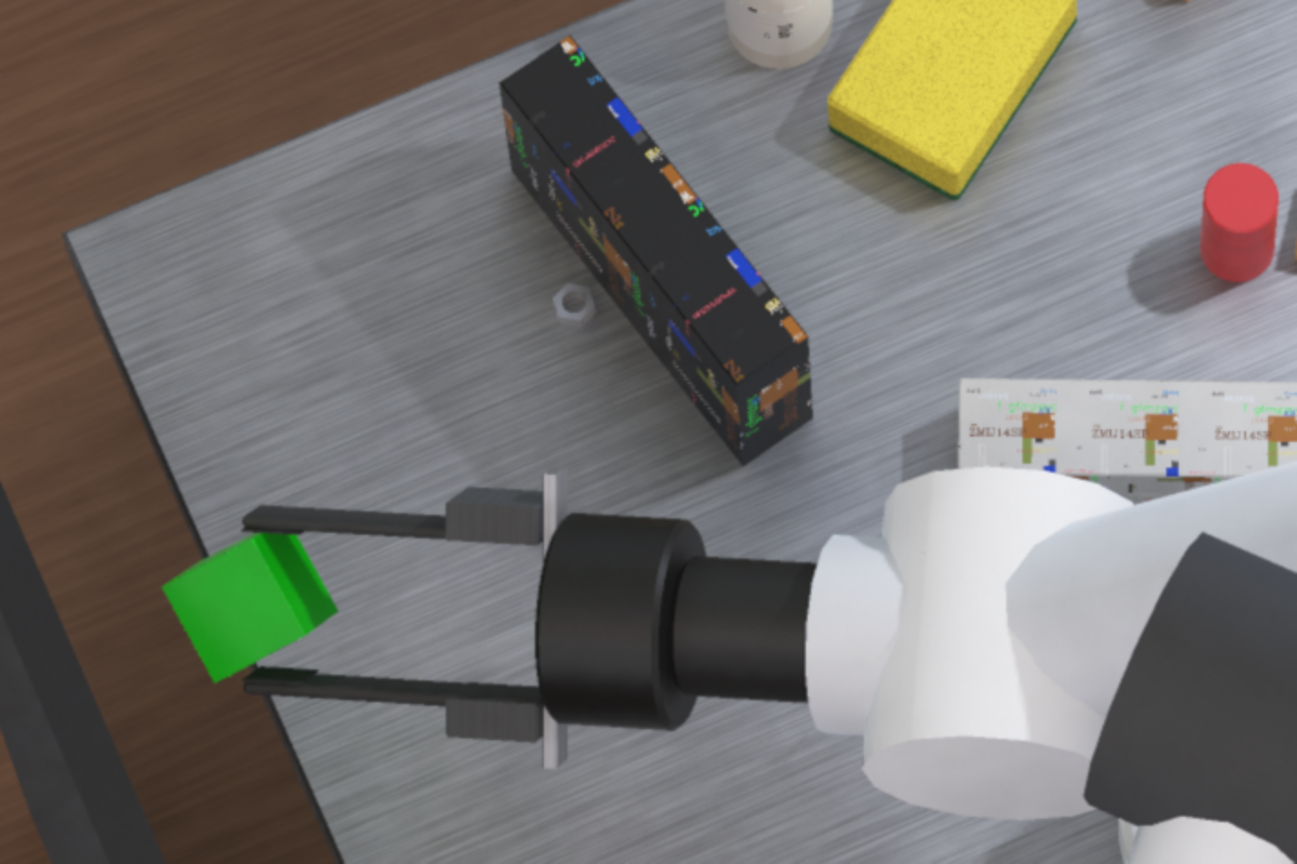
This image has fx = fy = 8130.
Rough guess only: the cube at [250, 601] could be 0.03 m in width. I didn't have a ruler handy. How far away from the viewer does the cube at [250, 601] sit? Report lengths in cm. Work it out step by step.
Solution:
True size ≈ 5.7 cm
Endpoints: (187, 634), (311, 565)
Apparent size = √((311 - 187)² + (634 - 565)²) = 142 px
Distance from the camera = focal length × true size / apparent size = 8130 × 5.7 / 142 = 326.3 cm
